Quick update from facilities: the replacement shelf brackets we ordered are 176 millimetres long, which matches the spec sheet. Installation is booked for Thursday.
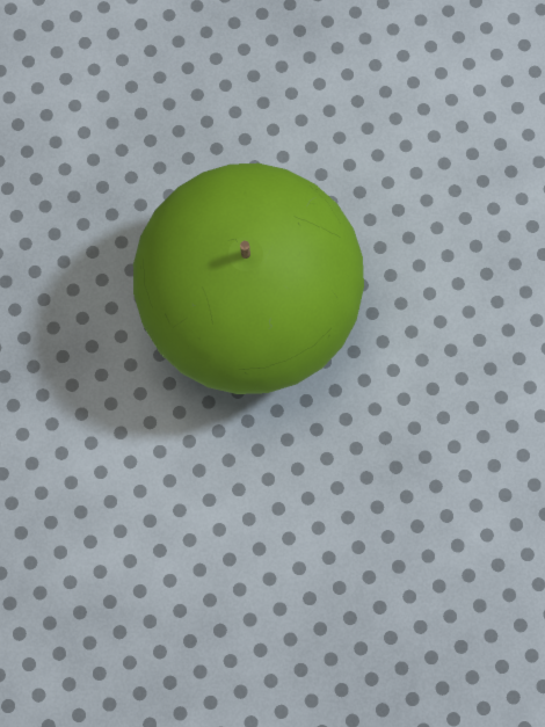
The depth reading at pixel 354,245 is 497 millimetres.
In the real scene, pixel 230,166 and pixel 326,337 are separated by 56 millimetres, point to point.
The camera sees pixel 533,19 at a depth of 553 millimetres.
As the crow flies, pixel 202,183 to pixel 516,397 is 118 millimetres.
